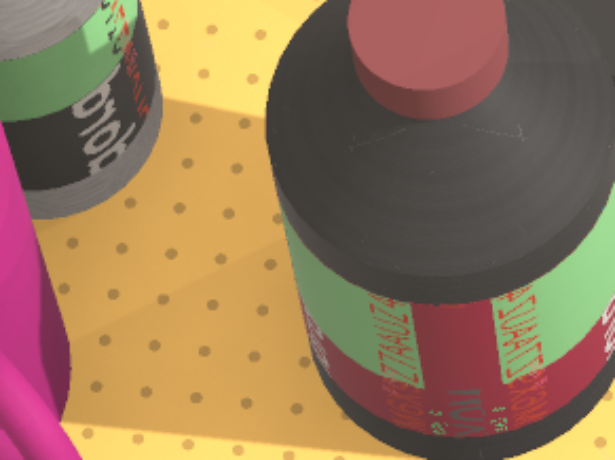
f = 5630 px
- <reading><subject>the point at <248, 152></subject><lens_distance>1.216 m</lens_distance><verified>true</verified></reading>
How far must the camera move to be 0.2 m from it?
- That would be 1.016 m.
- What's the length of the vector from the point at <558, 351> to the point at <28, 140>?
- It comes to 0.122 m.
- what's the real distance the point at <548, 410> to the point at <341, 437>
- I get 0.048 m.
